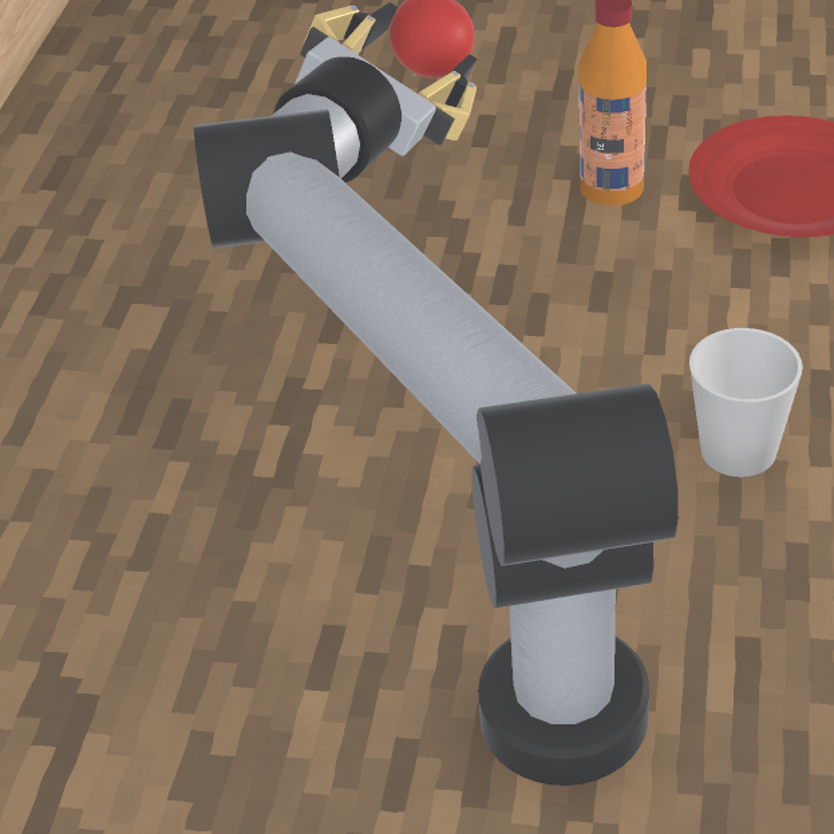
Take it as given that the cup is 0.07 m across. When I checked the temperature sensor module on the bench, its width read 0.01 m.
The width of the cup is 0.07 m.
